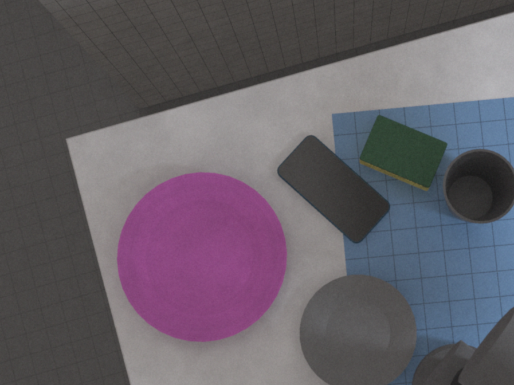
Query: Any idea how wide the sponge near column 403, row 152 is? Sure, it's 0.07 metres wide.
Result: 0.07 metres
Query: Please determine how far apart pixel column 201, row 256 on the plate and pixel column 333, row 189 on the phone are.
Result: 0.2 metres
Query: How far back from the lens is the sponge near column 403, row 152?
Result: 1.33 metres
